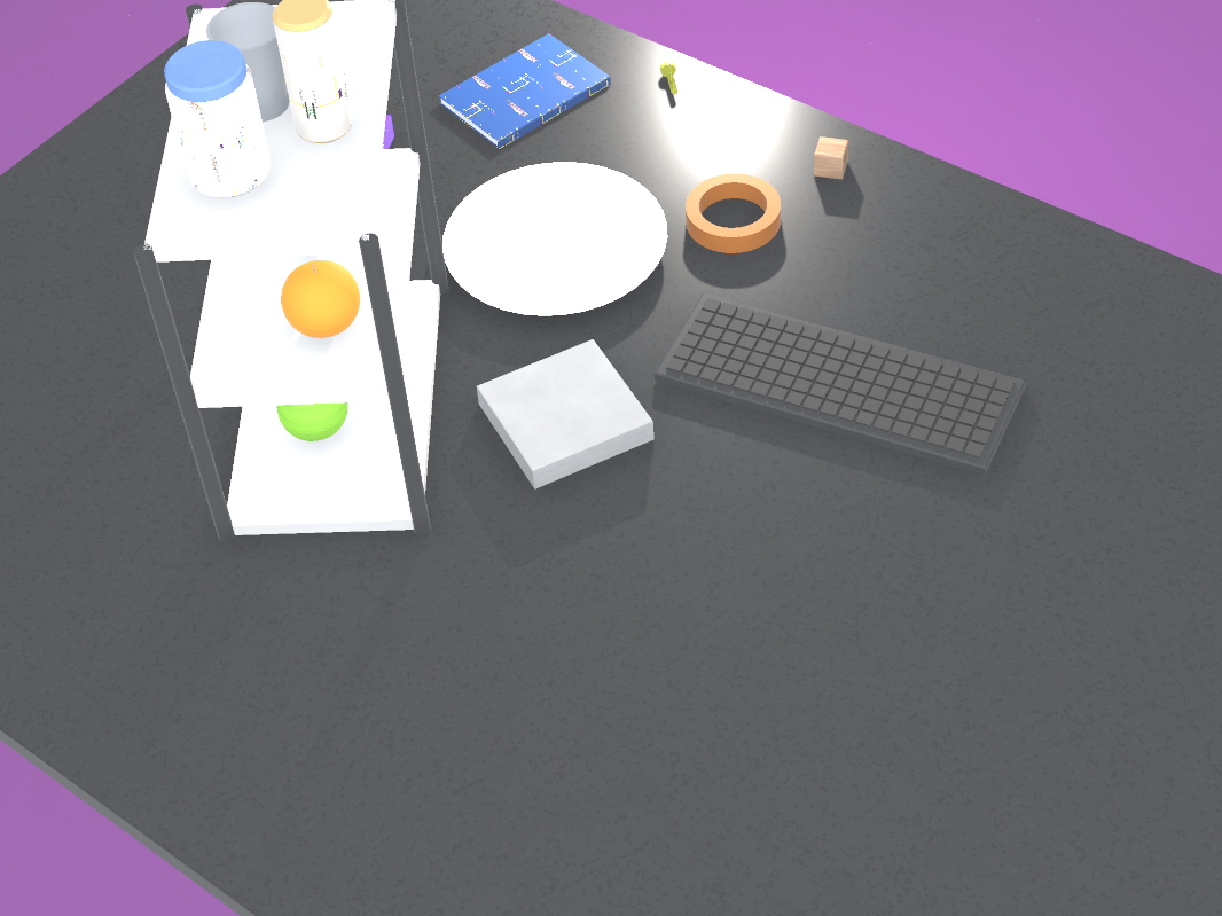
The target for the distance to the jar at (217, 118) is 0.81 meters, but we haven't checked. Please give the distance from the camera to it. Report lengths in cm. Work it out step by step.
True size ≈ 7.4 cm
Edges: (176, 129), (258, 108)
Size in pixels = √((258 − 176)² + (129 − 108)²) = 85 px
Focal length ≈ 2160 px
Depth = focal length × true size / size in pixels = 2160 × 7.4 / 85 = 188.0 cm
